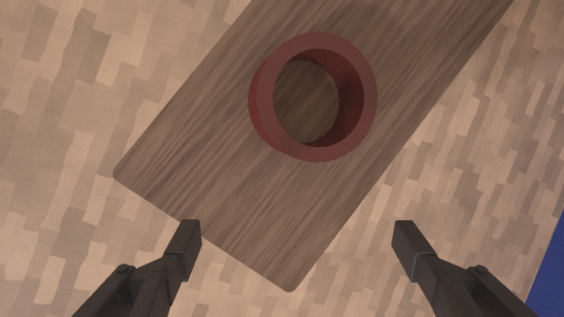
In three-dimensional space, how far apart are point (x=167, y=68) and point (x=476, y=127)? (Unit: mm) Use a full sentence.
The straight-line distance between point (x=167, y=68) and point (x=476, y=127) is 323 mm.
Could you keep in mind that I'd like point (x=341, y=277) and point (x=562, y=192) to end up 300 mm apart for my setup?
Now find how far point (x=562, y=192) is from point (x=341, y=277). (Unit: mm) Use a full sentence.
The direct distance between point (x=341, y=277) and point (x=562, y=192) works out to 306 mm.
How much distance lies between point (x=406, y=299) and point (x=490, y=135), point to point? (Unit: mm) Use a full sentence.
The direct distance between point (x=406, y=299) and point (x=490, y=135) works out to 207 mm.
